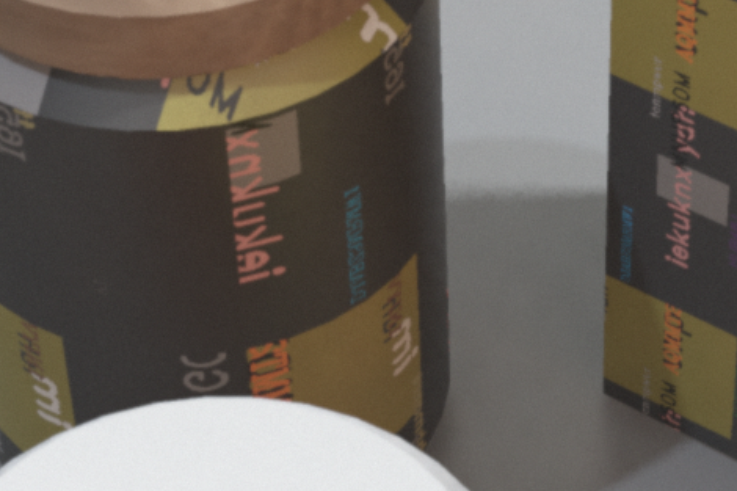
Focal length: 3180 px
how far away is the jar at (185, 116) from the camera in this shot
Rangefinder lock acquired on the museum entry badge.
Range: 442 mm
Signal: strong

446 mm from the camera.

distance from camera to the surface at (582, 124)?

It's roughly 589 mm from the lens.

